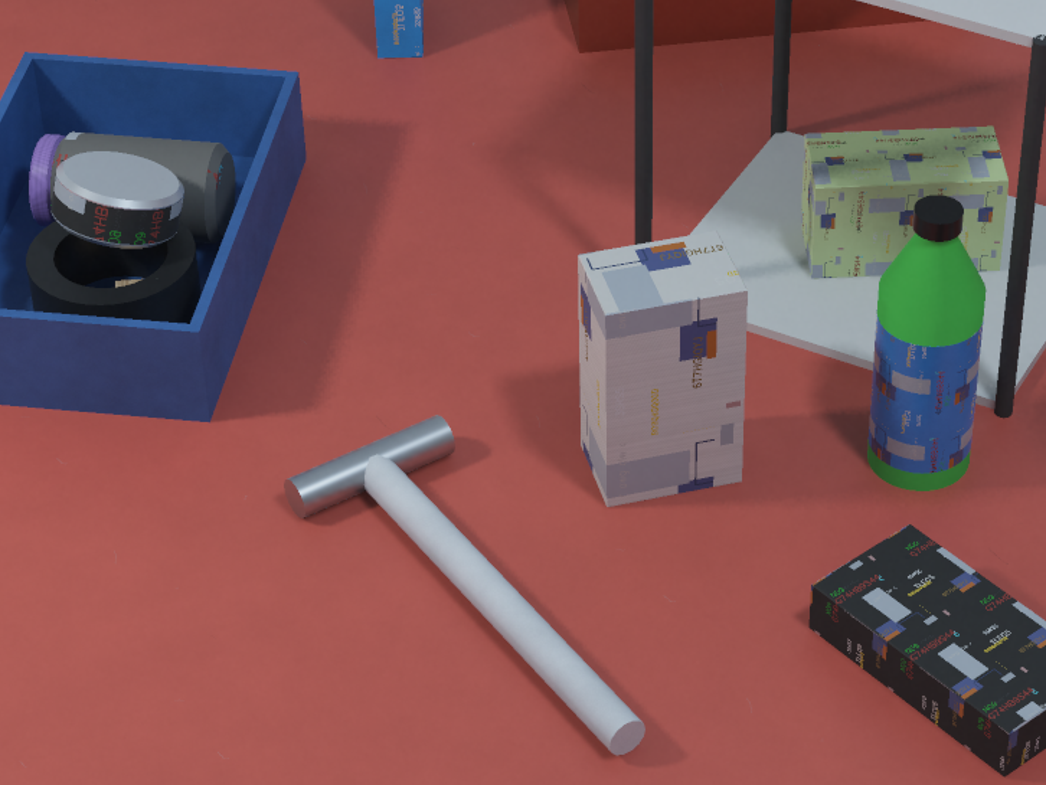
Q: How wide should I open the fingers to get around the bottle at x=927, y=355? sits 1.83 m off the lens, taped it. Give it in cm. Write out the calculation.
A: Depth = 183.0 cm (as stated)
Opposite edges: (874, 338), (981, 347)
Apparent span = √((981 − 874)² + (347 − 338)²) = 107 px
Focal length ≈ 2970 px
Actual span = depth × apparent span ÷ focal length = 183.0 × 107 ÷ 2970 = 6.6 cm
